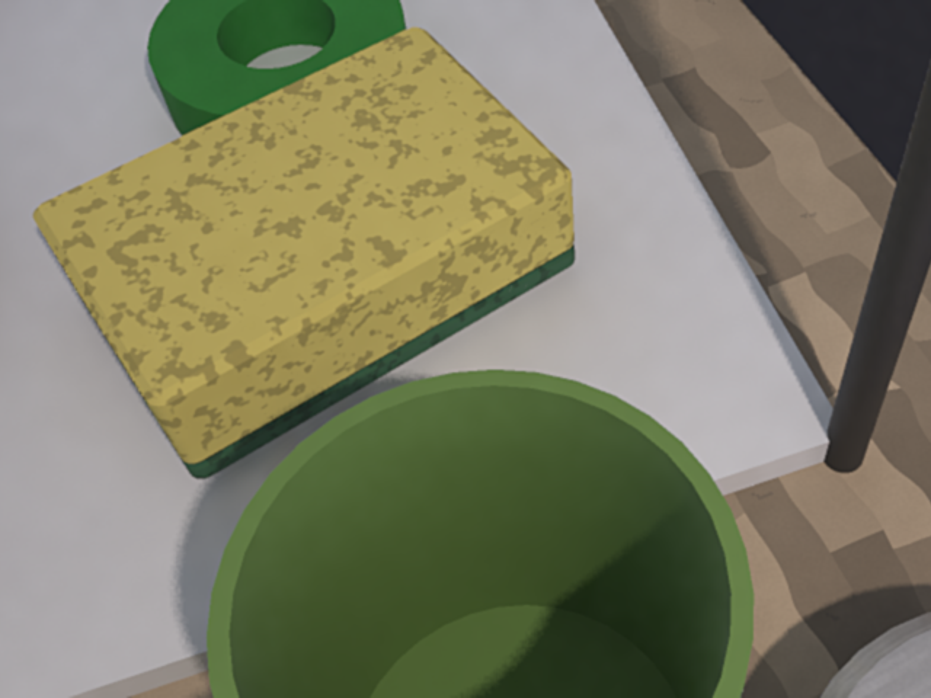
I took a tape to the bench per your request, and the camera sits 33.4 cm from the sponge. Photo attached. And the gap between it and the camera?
33.4 cm
